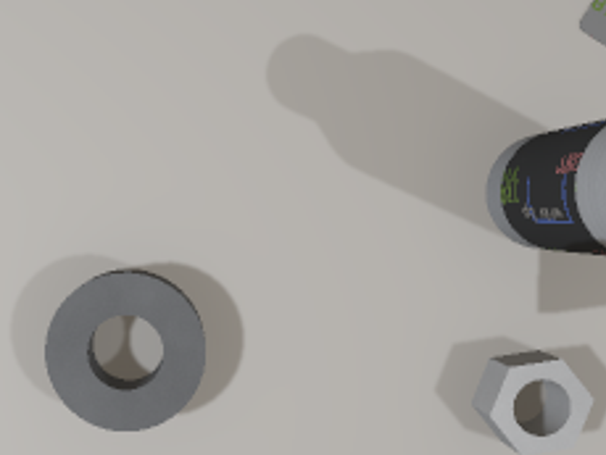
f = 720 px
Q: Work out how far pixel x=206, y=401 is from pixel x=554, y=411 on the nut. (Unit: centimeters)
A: 15.2 cm.
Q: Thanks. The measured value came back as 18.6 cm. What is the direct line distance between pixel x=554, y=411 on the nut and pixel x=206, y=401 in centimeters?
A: 18.6 cm.
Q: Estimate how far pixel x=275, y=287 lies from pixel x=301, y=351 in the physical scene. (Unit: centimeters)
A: 3.8 cm.
